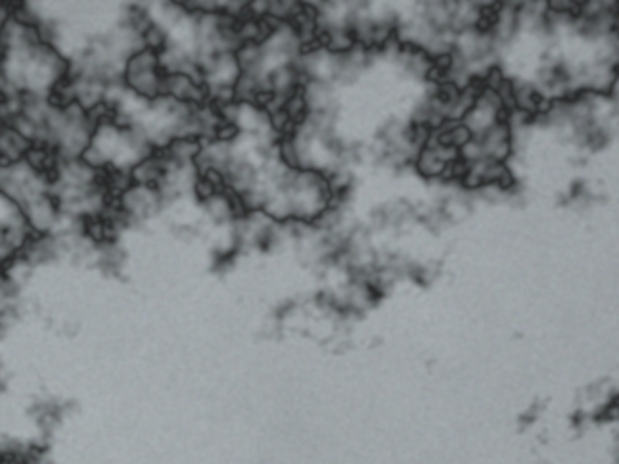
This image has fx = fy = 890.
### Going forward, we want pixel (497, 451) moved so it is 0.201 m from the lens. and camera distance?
Somewhere near 0.169 m.

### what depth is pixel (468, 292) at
Around 0.157 m.

